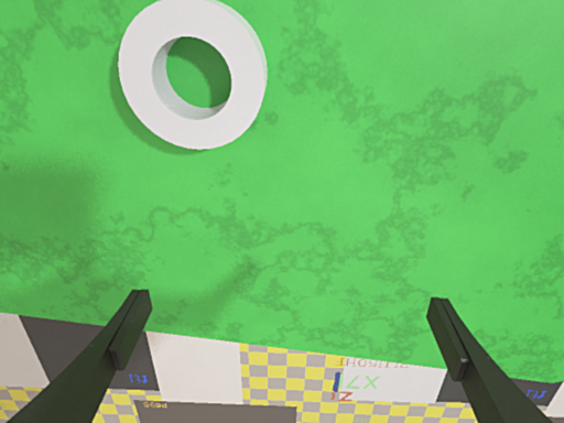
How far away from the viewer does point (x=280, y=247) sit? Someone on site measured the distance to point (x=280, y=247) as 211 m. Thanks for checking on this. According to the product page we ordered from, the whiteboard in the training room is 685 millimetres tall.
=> Roughly 211 millimetres. The 211 m figure must have the wrong number or unit.
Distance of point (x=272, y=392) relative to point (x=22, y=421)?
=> Looks like 232 millimetres.
